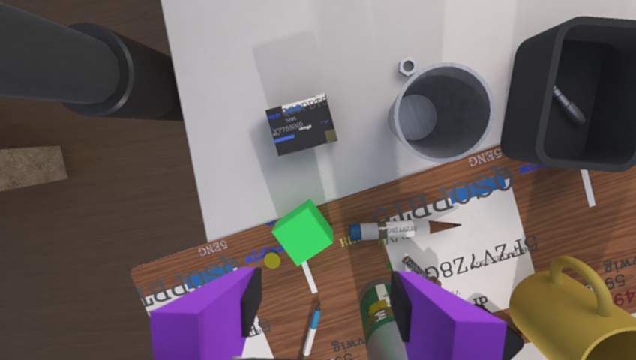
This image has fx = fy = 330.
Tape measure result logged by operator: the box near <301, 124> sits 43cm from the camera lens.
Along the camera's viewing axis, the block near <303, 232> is 42.8cm out.
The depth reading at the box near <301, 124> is 43cm.
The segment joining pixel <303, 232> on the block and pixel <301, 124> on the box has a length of 14.1cm.
